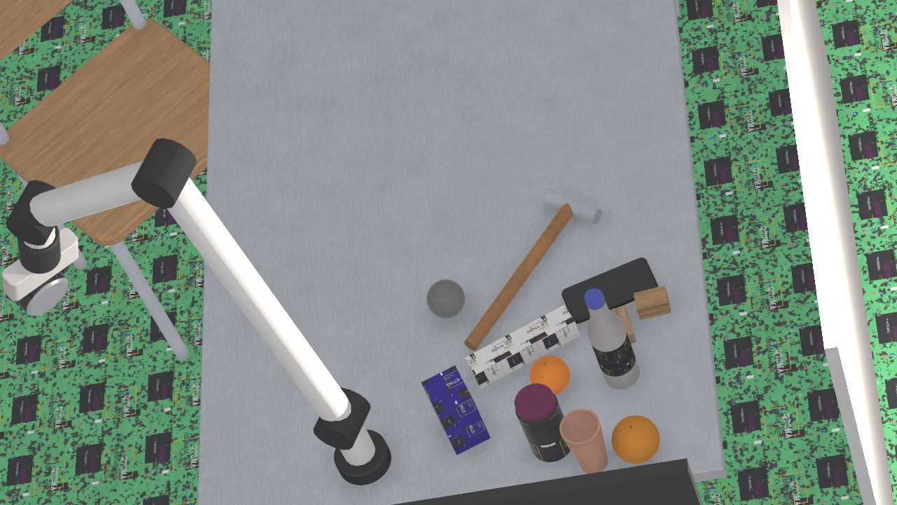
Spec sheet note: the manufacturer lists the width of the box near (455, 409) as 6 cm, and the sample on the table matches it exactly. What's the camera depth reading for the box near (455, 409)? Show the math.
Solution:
Actual size ≈ 6.0 cm (as stated)
Edges: (439, 418), (473, 401)
Apparent size = √((473 − 439)² + (418 − 401)²) = 38 px
Focal length ≈ 2710 px
Depth = focal length × actual size / apparent size = 2710 × 6.0 / 38 = 427.9 cm
